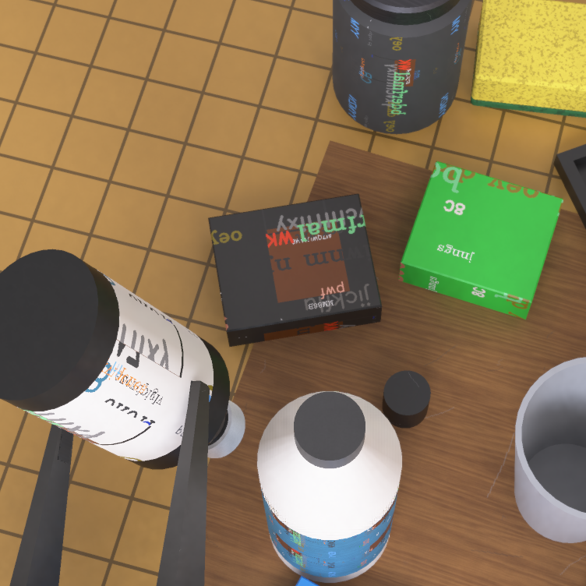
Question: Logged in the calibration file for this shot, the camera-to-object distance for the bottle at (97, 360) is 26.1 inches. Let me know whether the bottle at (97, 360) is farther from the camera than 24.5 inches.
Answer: yes

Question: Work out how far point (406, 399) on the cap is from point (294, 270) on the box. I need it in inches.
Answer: 4.3 inches

